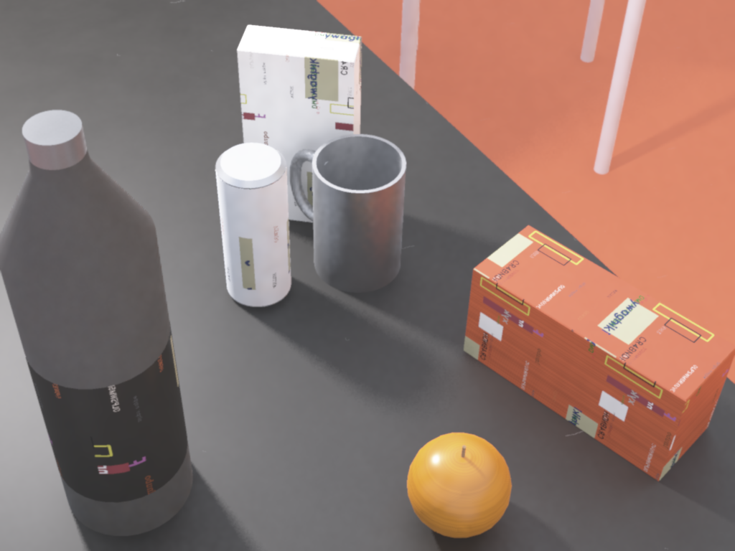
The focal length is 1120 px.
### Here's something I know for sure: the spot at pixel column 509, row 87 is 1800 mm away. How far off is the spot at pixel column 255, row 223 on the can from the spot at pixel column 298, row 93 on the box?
Approximately 93 mm

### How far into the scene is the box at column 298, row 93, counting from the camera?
Approximately 693 mm

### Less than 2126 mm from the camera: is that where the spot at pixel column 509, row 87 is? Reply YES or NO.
YES

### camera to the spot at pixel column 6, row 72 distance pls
Approximately 887 mm

